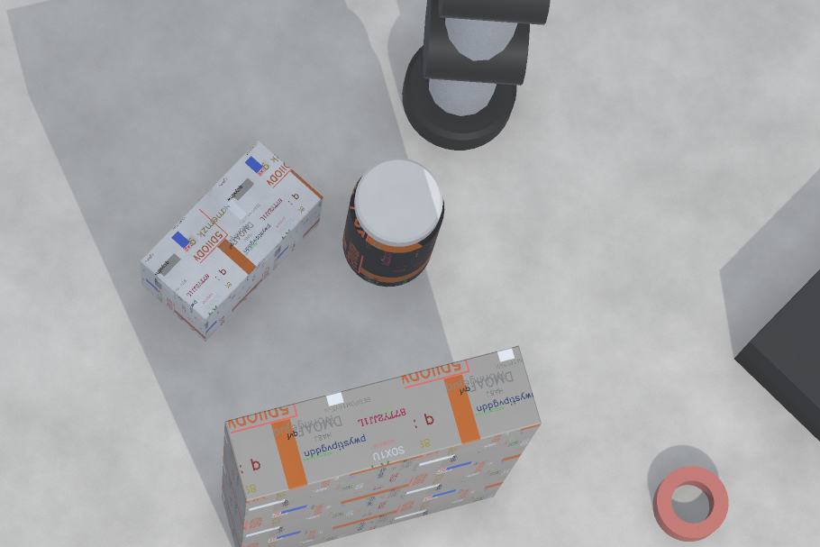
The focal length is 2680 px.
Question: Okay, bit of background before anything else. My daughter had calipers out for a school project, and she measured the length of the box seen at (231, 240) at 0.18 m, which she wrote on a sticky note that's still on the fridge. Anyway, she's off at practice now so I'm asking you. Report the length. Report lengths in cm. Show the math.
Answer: Actual span = 18.0 cm (given)
There's nothing to calculate: the length is 18.0 cm.
